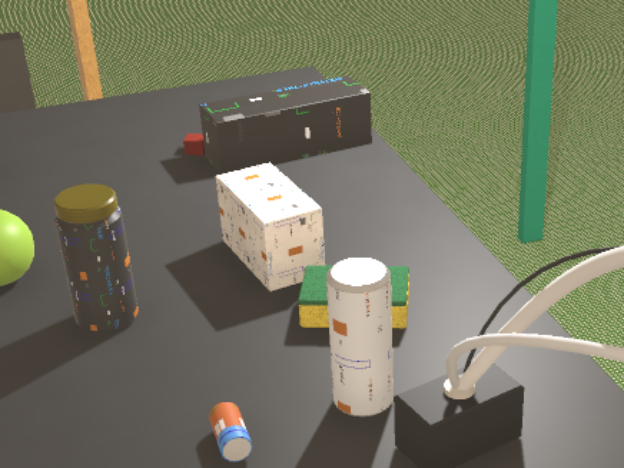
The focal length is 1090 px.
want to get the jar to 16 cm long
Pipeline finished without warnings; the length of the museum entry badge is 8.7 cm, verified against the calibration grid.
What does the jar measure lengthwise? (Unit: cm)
14.3 cm
